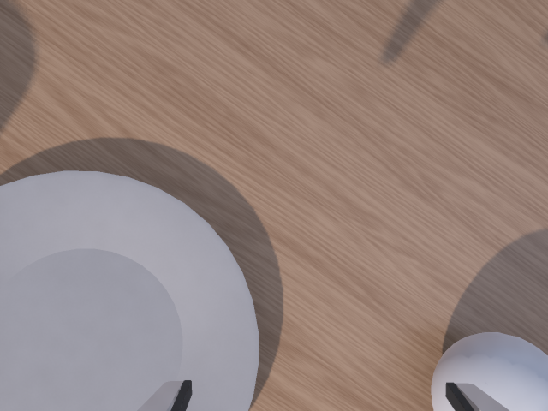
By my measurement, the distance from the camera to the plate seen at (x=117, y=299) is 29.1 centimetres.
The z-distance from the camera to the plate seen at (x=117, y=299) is 29.1 centimetres.
